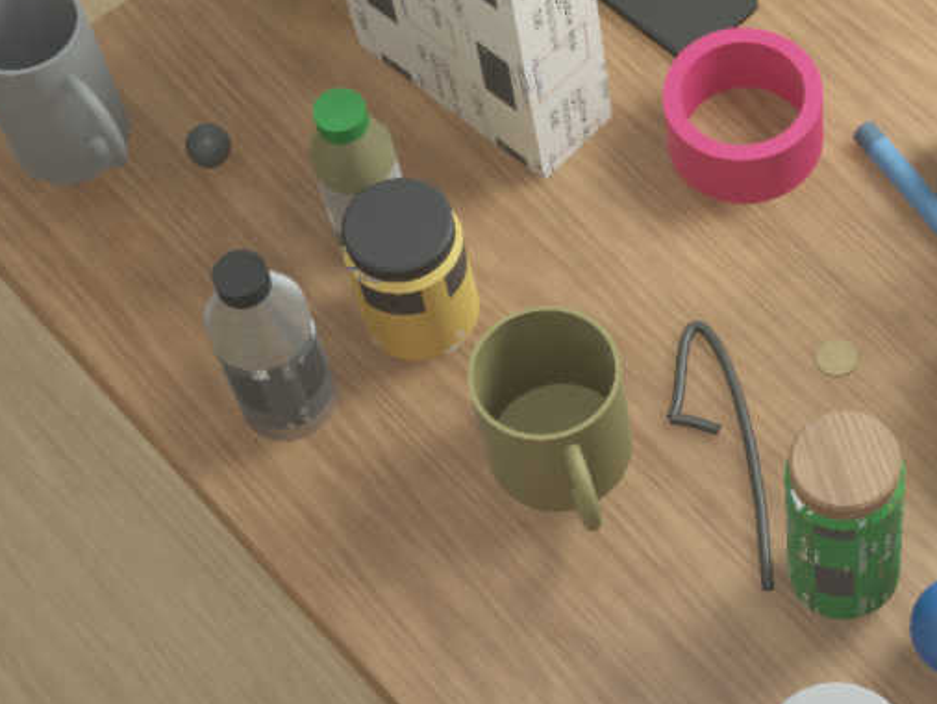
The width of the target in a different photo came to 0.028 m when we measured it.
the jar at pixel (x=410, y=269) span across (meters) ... 0.07
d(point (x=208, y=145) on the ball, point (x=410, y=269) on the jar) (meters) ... 0.21
